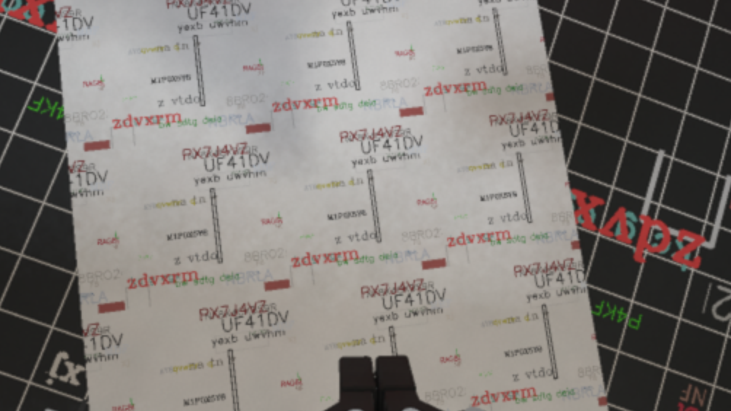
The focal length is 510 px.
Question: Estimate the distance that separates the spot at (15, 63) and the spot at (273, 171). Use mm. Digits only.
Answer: 116

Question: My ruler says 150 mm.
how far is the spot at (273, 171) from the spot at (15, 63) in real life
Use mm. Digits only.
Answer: 150

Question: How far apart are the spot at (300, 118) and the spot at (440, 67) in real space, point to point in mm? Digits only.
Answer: 86

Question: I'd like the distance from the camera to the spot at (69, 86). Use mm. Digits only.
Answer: 270

